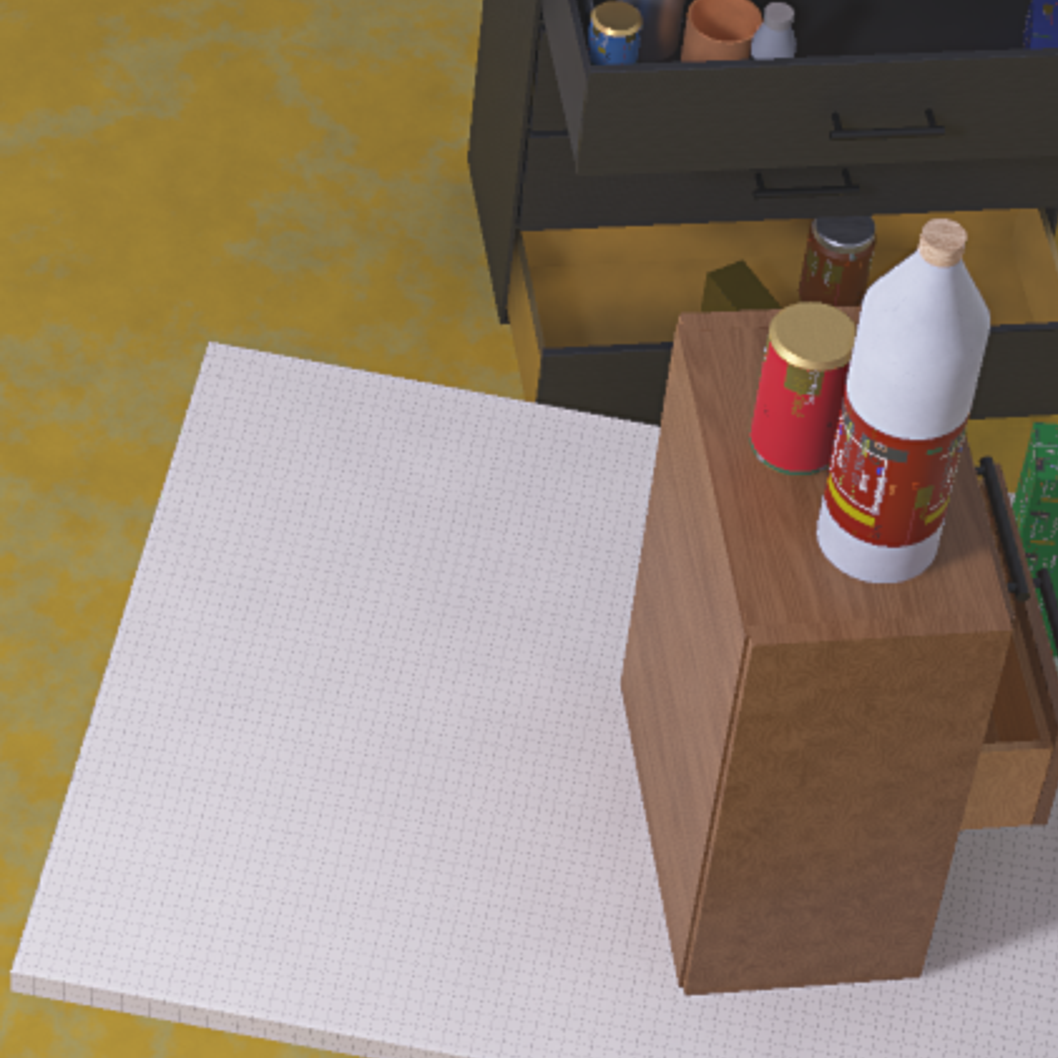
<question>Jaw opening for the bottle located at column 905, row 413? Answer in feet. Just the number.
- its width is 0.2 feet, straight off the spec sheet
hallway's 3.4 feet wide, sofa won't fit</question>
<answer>0.2</answer>
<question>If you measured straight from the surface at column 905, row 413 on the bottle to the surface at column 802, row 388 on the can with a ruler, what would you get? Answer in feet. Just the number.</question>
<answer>0.3</answer>
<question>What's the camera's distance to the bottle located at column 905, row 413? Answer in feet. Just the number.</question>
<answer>6.9</answer>
